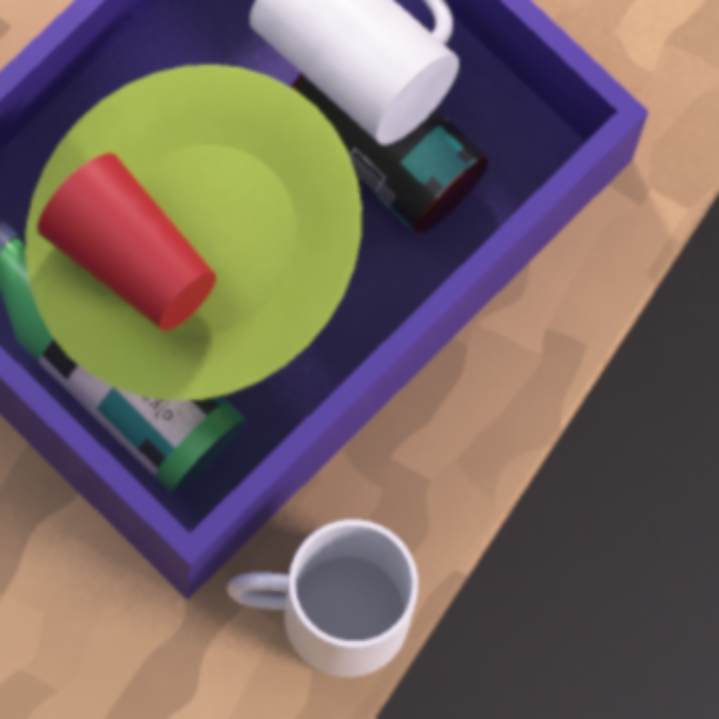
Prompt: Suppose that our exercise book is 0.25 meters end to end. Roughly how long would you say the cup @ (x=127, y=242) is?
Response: 0.11 meters

